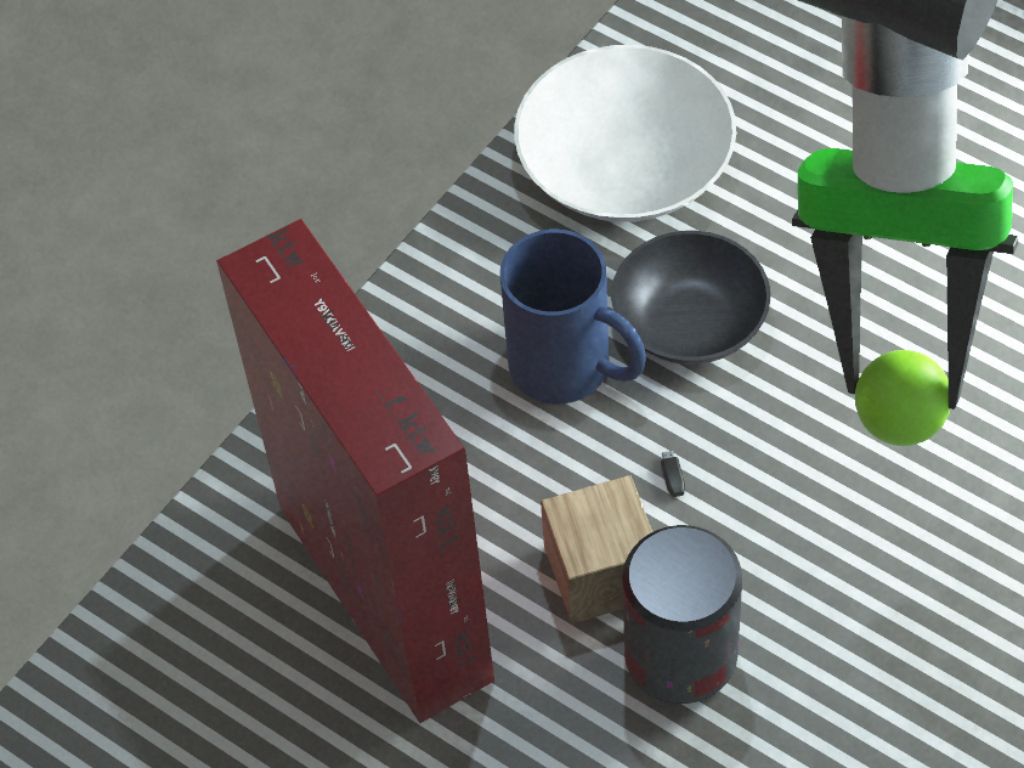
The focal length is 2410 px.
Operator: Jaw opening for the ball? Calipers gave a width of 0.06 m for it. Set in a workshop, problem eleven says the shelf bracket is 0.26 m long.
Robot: 0.06 m wide.
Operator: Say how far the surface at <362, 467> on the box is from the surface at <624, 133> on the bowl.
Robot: 0.63 m
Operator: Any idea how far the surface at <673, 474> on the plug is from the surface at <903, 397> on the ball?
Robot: I get 0.3 m.
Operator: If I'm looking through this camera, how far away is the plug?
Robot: 1.82 m.
